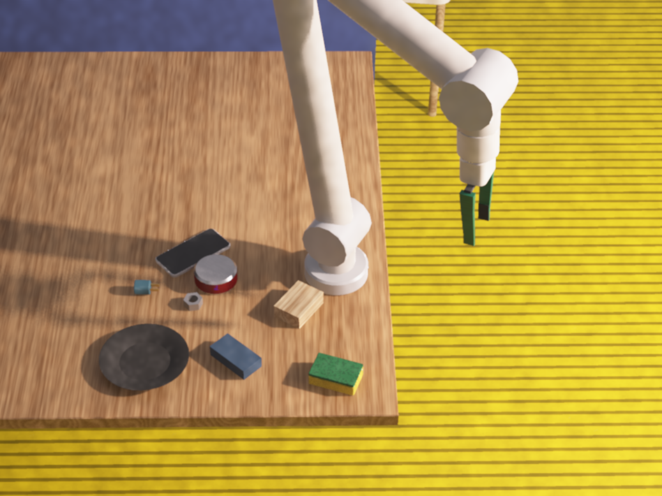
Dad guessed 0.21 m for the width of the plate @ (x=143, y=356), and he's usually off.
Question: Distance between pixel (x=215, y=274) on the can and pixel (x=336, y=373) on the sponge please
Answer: 0.34 m

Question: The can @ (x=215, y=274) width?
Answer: 0.08 m

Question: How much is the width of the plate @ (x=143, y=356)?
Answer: 0.17 m

